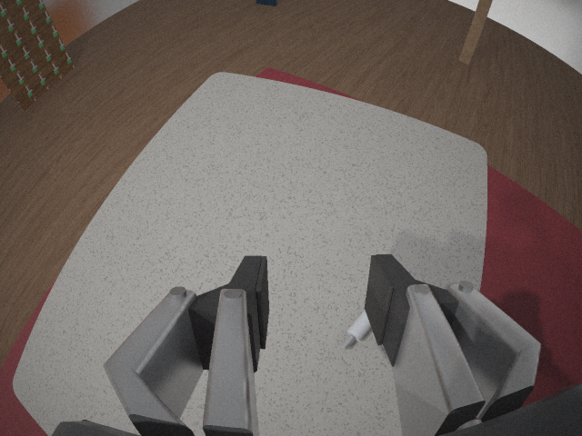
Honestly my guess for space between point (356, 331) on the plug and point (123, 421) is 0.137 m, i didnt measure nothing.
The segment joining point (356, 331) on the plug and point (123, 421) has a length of 0.191 m.
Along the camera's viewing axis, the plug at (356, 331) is 0.18 m out.
